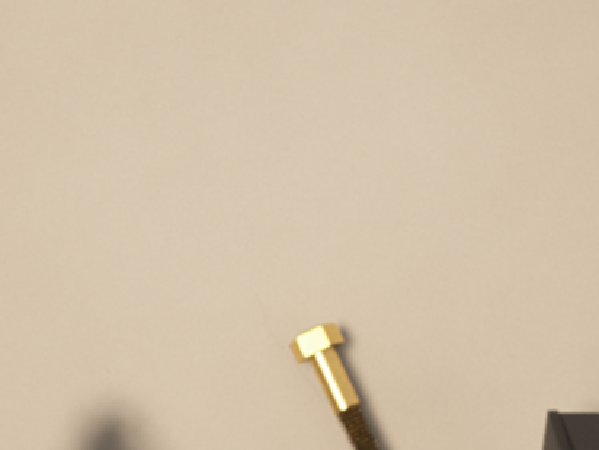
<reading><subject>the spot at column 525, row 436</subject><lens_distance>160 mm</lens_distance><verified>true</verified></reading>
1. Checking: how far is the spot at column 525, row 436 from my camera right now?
160 mm
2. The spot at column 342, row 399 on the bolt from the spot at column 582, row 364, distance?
44 mm
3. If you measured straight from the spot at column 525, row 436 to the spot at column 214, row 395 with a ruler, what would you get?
59 mm
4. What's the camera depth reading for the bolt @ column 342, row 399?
161 mm
